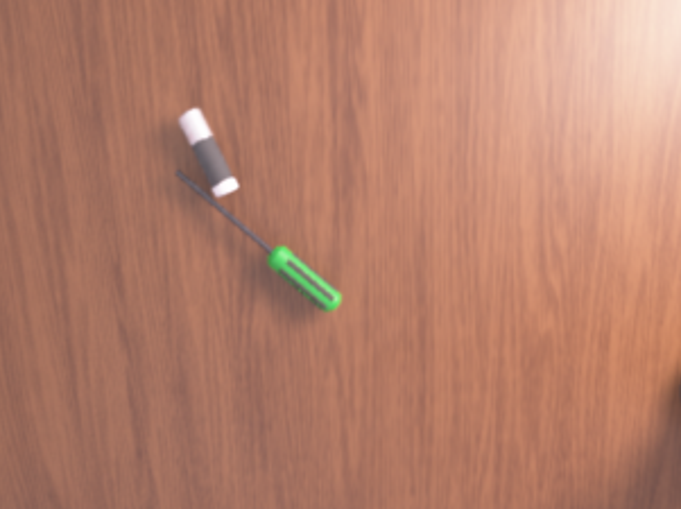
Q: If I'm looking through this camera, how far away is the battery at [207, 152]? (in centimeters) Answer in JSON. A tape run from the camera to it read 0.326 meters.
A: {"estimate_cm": 32.6}
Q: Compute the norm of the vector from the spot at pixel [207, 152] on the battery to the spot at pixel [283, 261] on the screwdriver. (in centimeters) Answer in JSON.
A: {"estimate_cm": 7.8}
